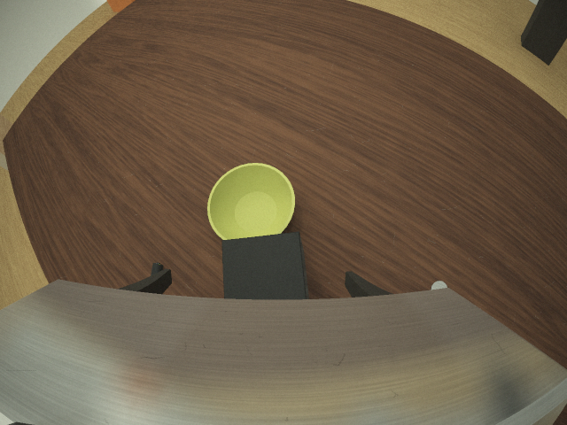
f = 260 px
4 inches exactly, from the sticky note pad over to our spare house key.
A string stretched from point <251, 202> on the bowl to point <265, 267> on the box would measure 5.1 inches.
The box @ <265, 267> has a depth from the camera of 8.2 inches.
